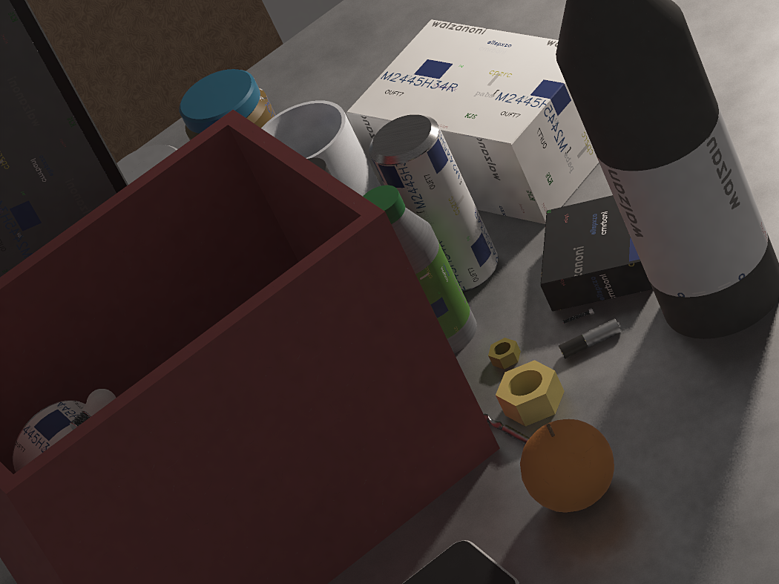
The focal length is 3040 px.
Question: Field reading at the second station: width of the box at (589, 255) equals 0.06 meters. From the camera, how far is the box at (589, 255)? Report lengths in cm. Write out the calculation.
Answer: Physical size = 6.0 cm (your figure)
Opposite edges: (542, 262), (632, 242)
Size in pixels = sqrt((632 - 542)^2 + (262 - 242)^2) = 92 px
Distance from the camera = focal length * physical size / size in pixels = 3040 * 6.0 / 92 = 198.3 cm
